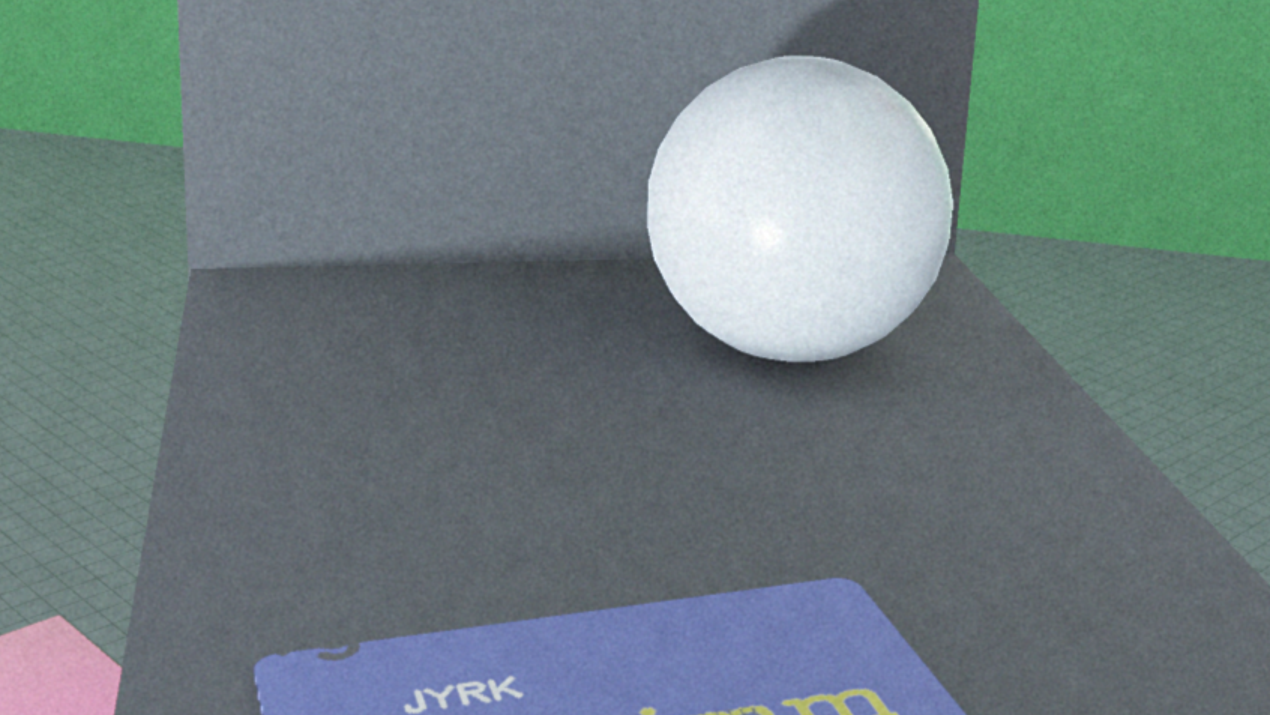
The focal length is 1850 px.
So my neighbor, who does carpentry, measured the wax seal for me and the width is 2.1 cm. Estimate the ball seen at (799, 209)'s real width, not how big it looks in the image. 5.5 cm
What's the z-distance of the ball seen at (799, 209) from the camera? 31.8 cm
